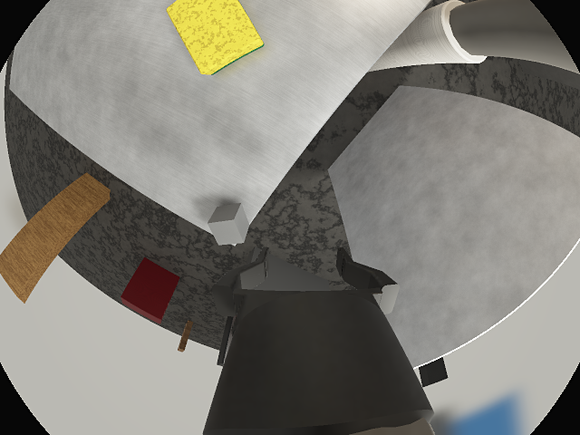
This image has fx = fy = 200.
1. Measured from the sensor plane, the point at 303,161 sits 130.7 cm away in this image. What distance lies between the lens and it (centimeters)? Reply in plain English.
Relative to the camera, the point at 303,161 sits at a depth of 130.7 cm.
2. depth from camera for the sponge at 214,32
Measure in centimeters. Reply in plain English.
In camera coordinates, the sponge at 214,32 has a depth of 15.4 cm.
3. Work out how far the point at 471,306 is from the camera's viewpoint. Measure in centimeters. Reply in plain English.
Along the camera's viewing axis, the point at 471,306 is 25.6 cm out.
